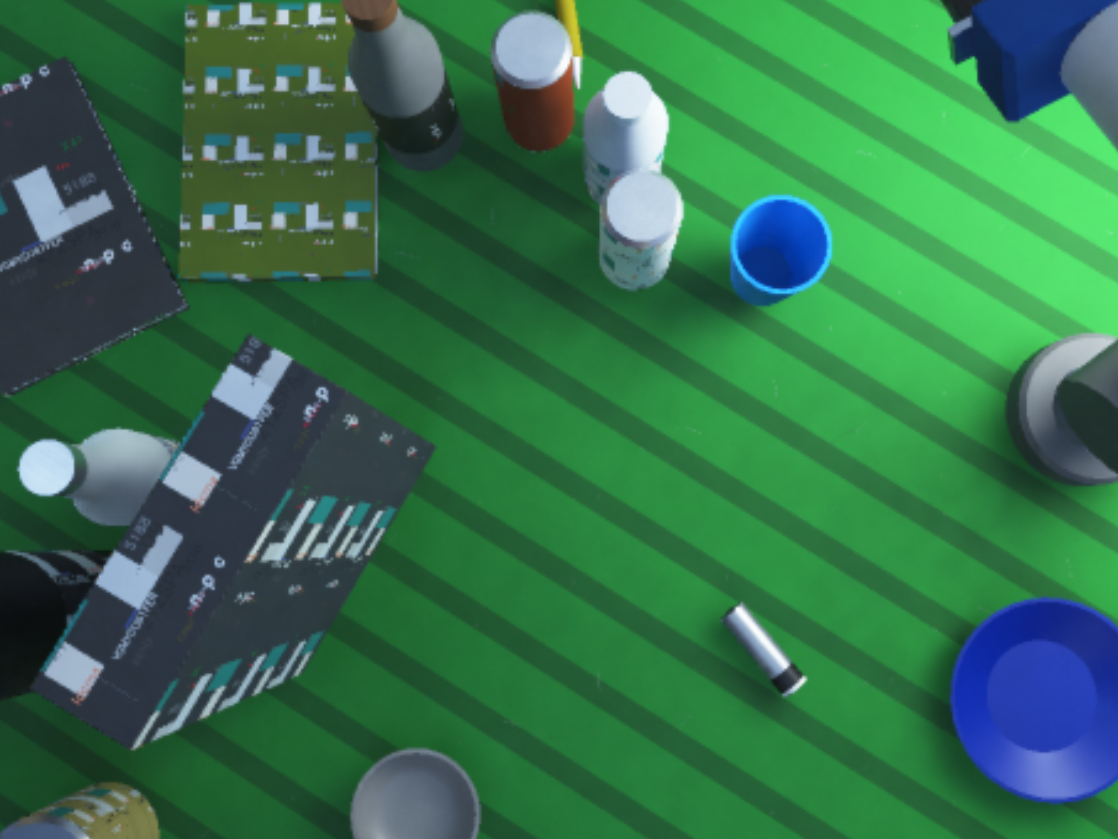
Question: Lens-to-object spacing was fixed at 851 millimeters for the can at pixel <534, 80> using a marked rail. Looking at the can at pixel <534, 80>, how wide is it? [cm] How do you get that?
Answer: Distance from the camera = 85.1 cm, as given
Edge pixels: (498, 81), (572, 78)
Size in the image = sqrt((572 - 498)**2 + (81 - 78)**2) = 74 px
Focal length ~ 1190 px
Physical size = distance from the camera * size in the image / focal length = 85.1 * 74 / 1190 = 5.3 cm
